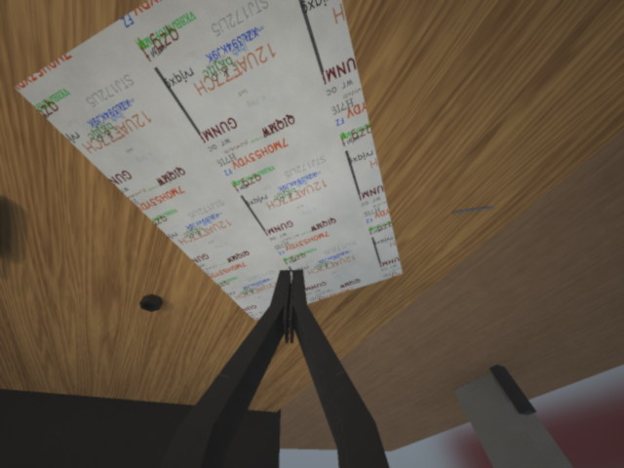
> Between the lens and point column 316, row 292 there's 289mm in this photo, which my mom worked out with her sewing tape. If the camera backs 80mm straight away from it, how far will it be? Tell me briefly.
That comes to 369mm.
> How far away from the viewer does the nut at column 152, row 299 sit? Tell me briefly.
Relative to the camera, the nut at column 152, row 299 sits at a depth of 262mm.
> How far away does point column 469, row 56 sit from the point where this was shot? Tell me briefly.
Point column 469, row 56 sits 153mm from the camera.
